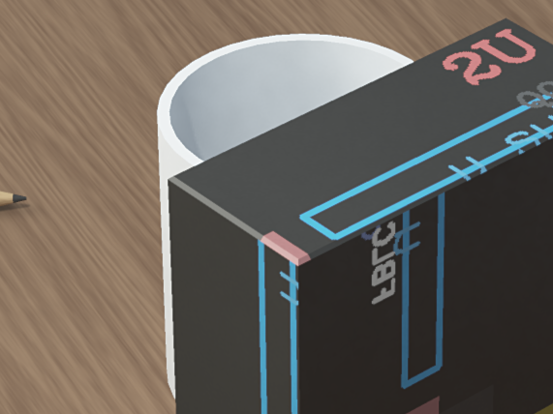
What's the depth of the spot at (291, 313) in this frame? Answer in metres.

0.693

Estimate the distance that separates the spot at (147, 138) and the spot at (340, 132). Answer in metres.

0.326

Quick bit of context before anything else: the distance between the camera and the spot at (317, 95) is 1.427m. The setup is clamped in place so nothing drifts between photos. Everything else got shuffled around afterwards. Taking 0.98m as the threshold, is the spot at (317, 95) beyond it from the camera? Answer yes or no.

Yes

